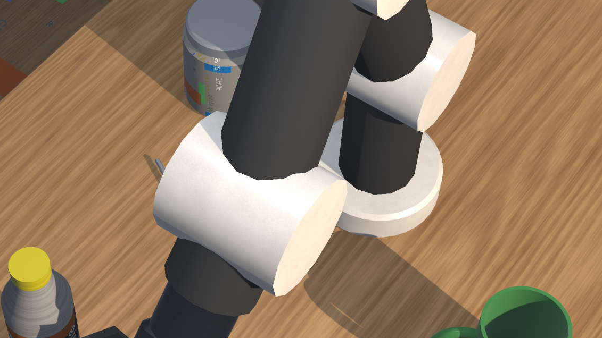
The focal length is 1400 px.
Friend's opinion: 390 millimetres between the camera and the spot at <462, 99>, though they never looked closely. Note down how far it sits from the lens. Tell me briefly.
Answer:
Maybe 1330 millimetres.
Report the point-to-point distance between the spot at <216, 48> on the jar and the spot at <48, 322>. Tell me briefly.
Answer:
303 millimetres
